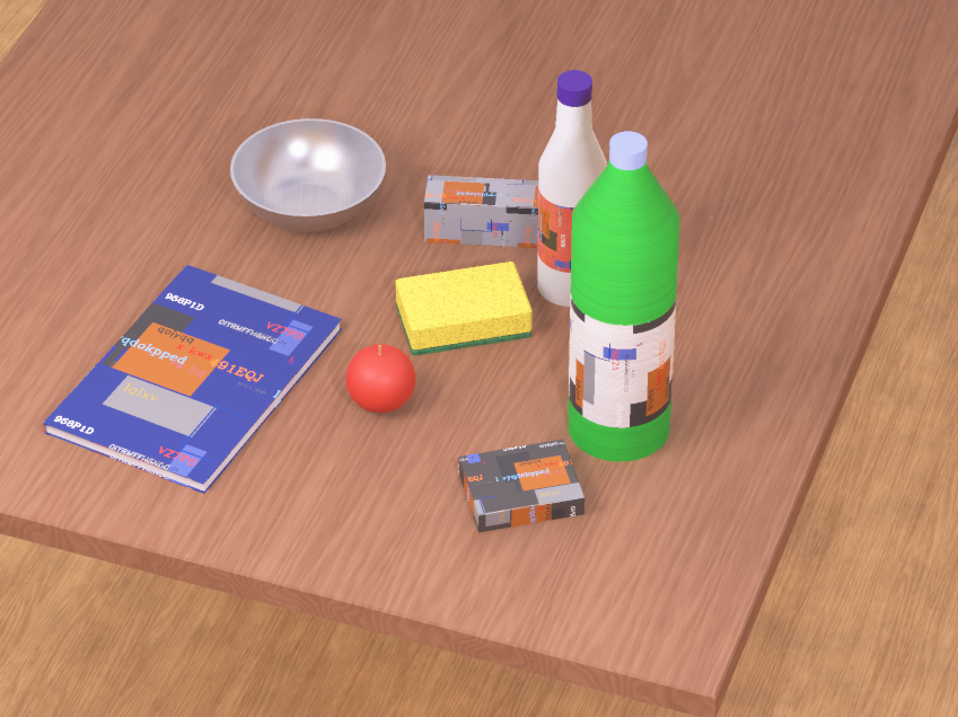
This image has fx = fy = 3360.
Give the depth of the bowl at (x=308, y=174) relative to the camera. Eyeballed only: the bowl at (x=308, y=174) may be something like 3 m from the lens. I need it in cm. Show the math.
True span ≈ 14.0 cm
Edge pixels: (231, 175), (384, 175)
Apparent span = 384 − 231 = 153 px
Depth = focal length × true span ÷ apparent span = 3360 × 14.0 ÷ 153 = 307.5 cm
